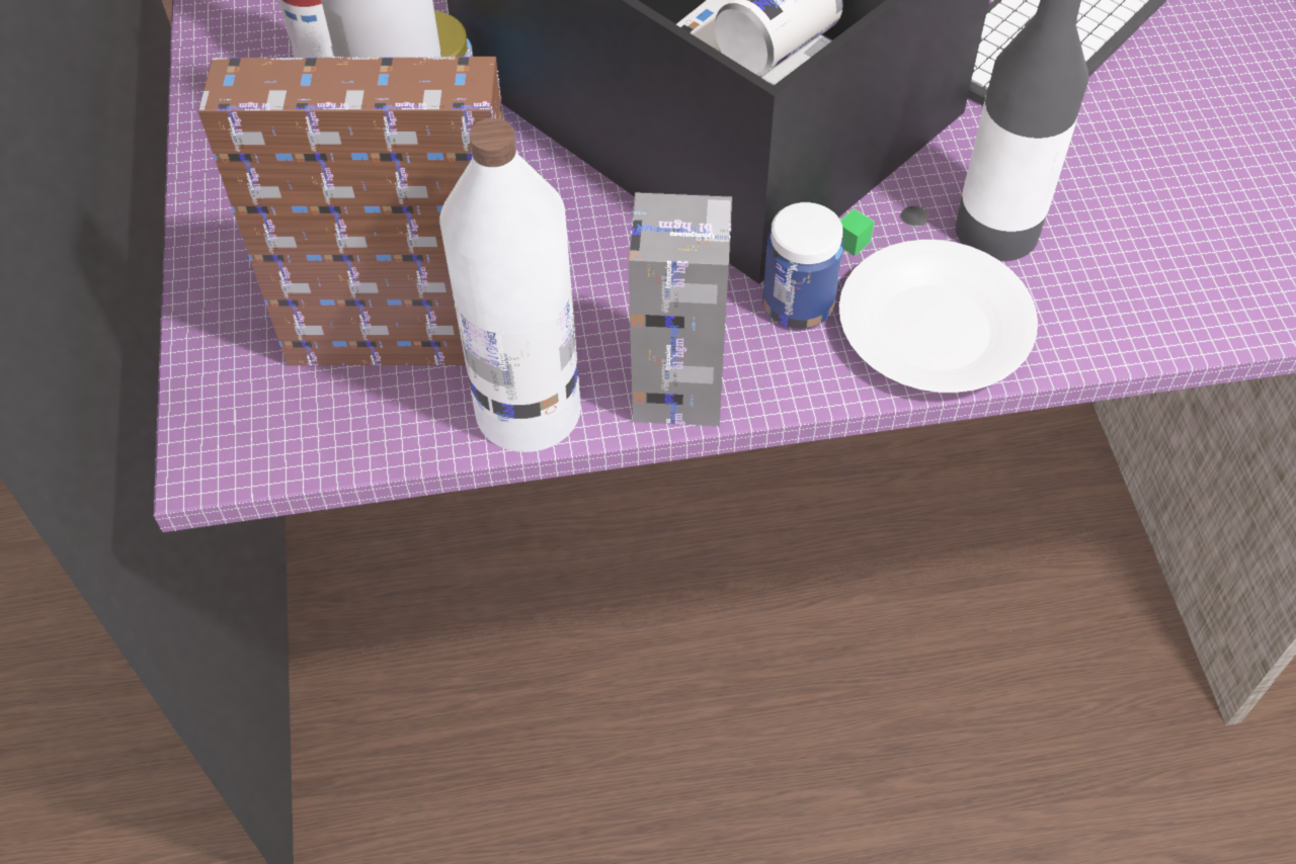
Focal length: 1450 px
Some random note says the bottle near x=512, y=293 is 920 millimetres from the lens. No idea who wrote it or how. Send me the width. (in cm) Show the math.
Distance: about 104.7 cm
Edges: (453, 289), (569, 280)
Size in pixels = sqrt((569 - 453)^2 + (289 - 280)^2) = 116 px
Real size = distance * size in pixels / focal length = 104.7 * 116 / 1450 = 8.4 cm
